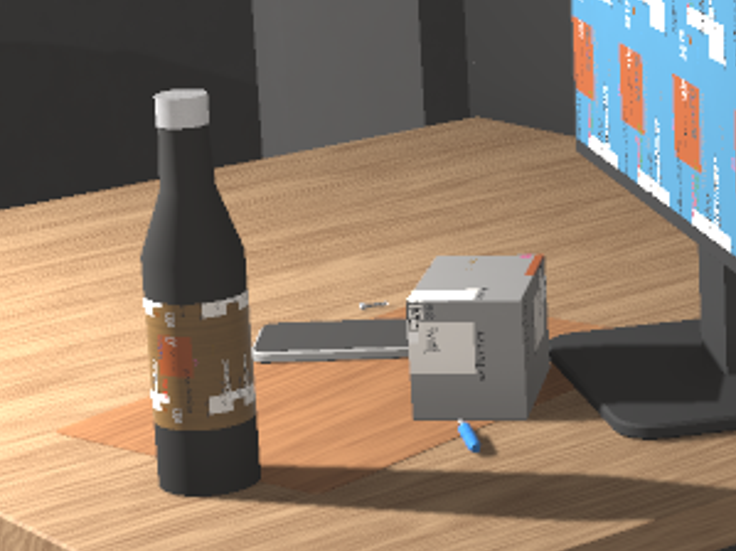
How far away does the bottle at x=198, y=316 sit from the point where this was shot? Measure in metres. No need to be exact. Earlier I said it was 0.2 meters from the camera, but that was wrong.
1.6

